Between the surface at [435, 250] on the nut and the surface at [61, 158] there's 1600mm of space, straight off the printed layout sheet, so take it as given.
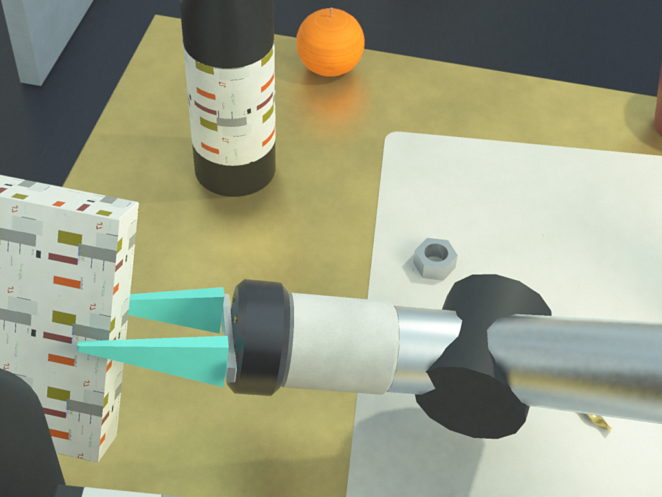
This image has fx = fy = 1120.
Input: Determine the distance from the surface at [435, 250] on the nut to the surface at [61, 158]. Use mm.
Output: 1600mm
